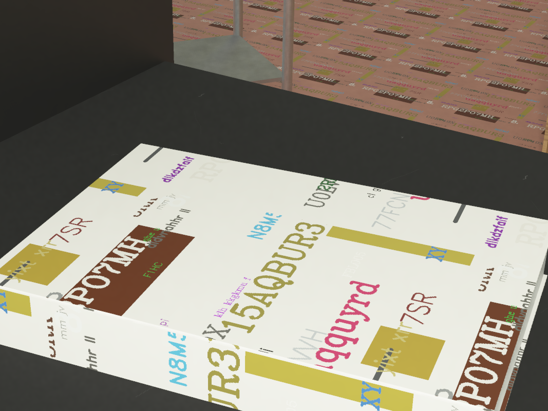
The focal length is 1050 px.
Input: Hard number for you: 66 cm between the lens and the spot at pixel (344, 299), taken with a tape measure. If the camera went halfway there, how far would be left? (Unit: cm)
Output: 33 cm
